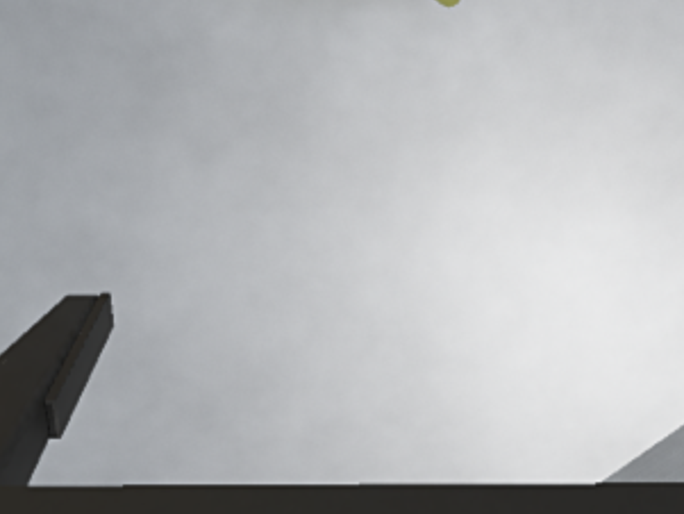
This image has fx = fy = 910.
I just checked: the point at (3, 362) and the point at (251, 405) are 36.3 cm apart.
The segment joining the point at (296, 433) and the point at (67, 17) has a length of 23.5 cm.
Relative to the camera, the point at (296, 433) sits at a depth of 48.7 cm.
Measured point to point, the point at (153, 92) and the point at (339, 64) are 8.5 cm apart.
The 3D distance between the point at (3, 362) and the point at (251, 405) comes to 36.3 cm.
